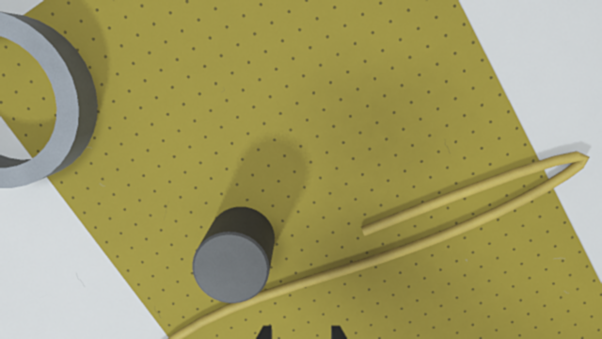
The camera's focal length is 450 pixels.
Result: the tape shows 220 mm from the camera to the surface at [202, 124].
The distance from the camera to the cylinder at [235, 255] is 196 mm.
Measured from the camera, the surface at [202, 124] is 220 mm away.
